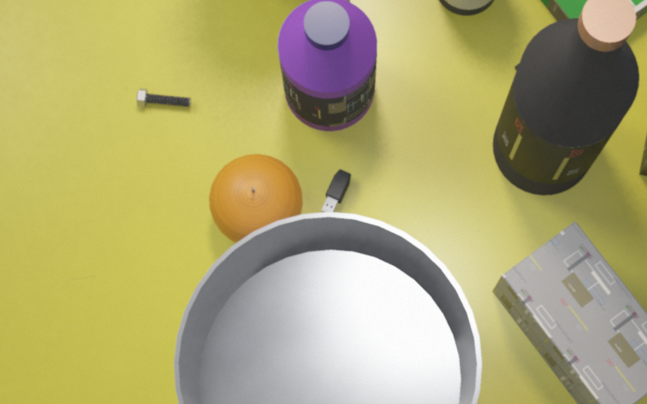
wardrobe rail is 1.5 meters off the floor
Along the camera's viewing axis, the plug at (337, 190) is 1.135 meters out.
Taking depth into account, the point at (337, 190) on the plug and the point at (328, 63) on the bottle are 0.13 meters apart.
